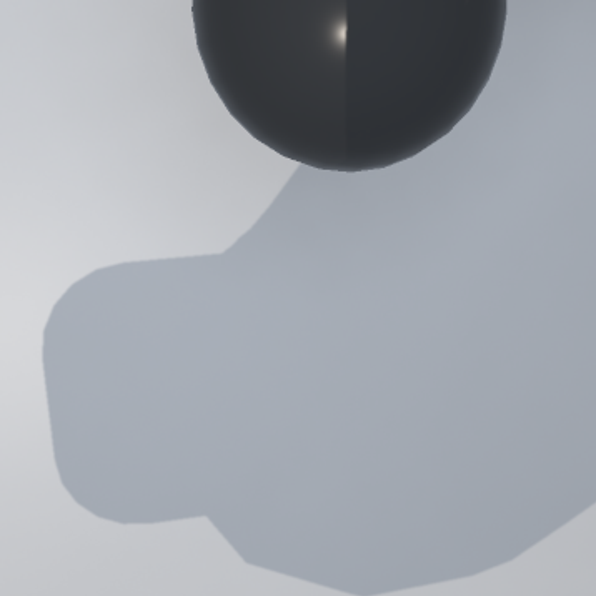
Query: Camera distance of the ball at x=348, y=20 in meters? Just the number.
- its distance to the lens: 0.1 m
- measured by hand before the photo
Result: 0.1
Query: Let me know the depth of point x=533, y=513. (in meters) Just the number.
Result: 0.18
